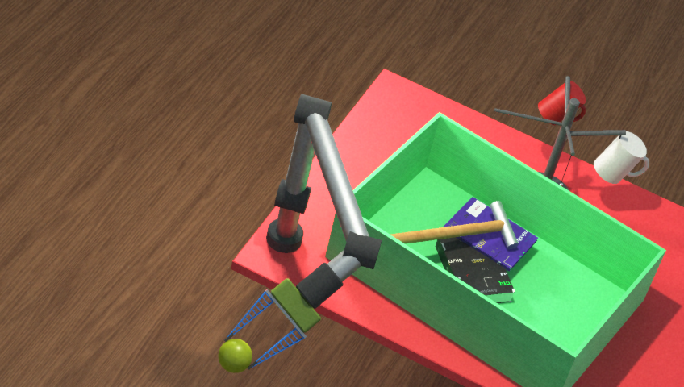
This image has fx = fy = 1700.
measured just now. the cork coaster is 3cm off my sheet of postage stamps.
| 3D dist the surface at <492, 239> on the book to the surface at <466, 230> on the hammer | 9cm |
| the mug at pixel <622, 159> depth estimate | 382cm |
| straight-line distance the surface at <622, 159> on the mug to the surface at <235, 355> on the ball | 107cm |
